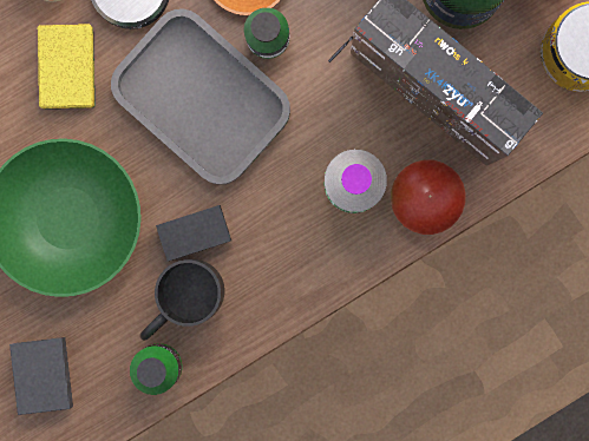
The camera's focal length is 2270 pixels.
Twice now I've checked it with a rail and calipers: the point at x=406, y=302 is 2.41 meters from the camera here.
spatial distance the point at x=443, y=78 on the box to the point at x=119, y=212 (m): 0.33
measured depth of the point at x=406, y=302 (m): 2.41
